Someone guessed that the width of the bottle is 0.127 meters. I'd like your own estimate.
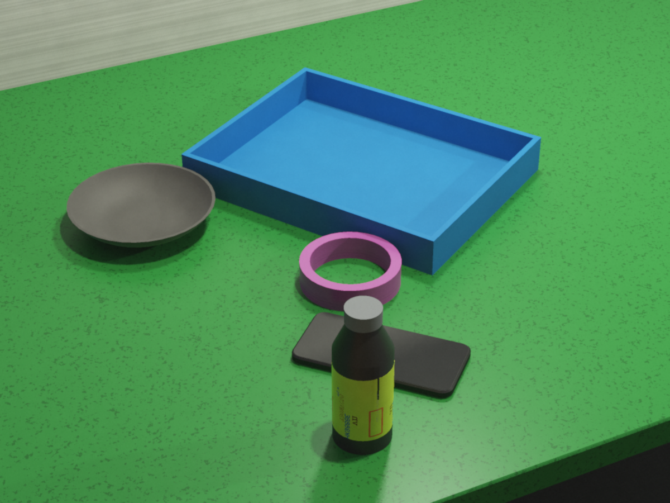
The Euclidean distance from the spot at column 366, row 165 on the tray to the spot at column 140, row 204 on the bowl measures 0.243 meters.
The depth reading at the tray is 1.489 meters.
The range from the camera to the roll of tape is 1.348 meters.
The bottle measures 0.048 meters across.
